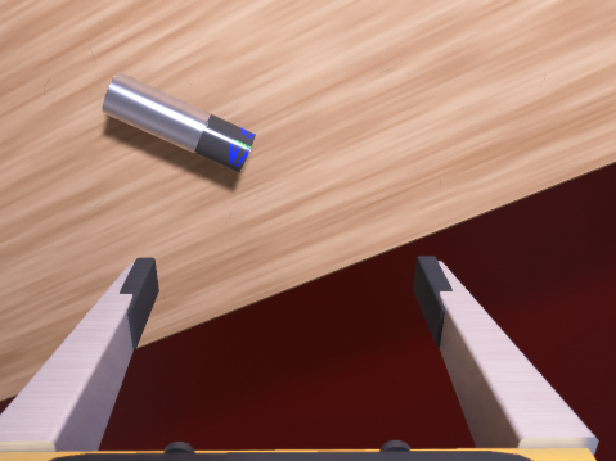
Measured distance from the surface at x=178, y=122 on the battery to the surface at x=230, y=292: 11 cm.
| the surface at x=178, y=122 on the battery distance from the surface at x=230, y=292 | 11 cm |
